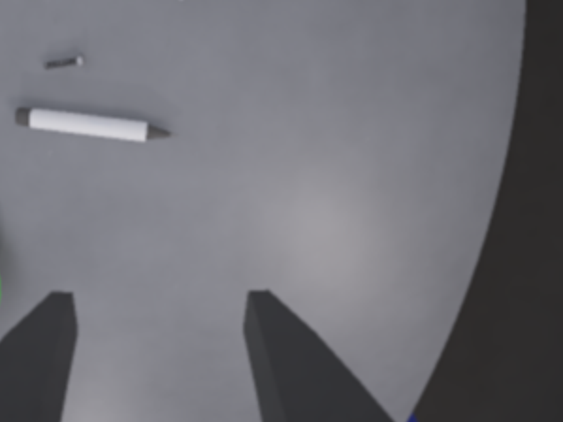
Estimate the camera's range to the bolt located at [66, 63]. 23.7 centimetres
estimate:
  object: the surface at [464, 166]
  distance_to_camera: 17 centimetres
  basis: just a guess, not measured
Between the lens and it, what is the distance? 36.1 centimetres
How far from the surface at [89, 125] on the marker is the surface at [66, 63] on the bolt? 4.3 centimetres
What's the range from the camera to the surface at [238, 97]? 28.3 centimetres
